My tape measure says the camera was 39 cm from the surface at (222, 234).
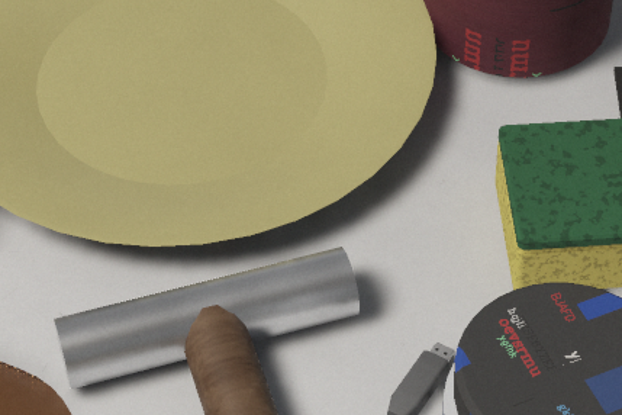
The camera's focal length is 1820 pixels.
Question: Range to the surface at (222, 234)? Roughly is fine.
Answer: 39 cm

